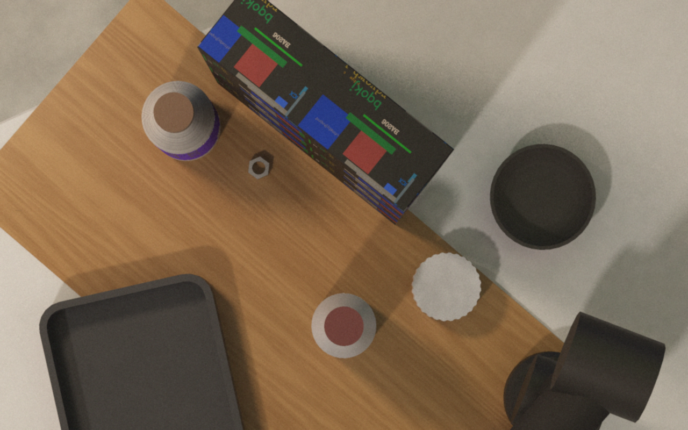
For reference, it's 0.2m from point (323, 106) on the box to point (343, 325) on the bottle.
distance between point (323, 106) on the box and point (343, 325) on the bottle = 0.2m
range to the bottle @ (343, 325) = 1.75m
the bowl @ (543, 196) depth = 1.88m
